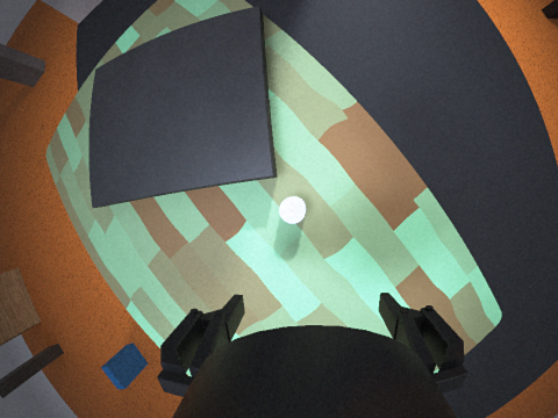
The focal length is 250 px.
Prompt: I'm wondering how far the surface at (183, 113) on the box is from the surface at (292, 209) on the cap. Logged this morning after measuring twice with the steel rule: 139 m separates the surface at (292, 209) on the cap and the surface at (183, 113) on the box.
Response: About 139 millimetres, going by the photo. Is 139 m a typo?

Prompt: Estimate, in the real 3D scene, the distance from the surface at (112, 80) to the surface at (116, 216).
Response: 165 millimetres

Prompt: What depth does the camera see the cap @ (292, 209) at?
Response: 208 millimetres.

